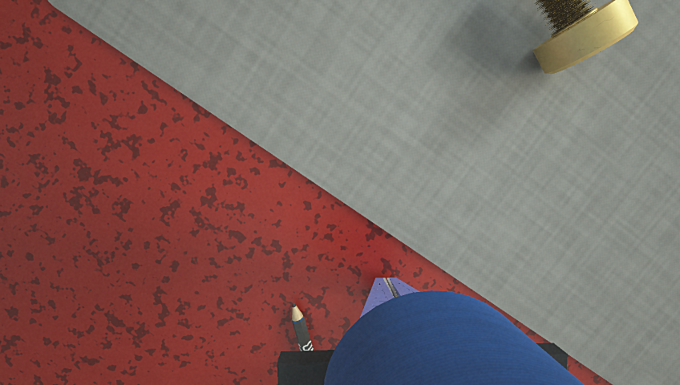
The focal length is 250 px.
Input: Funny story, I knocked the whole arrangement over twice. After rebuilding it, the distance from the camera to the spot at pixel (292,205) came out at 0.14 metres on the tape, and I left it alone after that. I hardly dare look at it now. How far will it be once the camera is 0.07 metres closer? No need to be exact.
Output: 0.07 metres.
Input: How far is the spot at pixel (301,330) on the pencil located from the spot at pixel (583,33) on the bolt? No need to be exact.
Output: 0.2 metres.
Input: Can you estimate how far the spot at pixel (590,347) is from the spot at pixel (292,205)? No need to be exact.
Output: 0.2 metres.
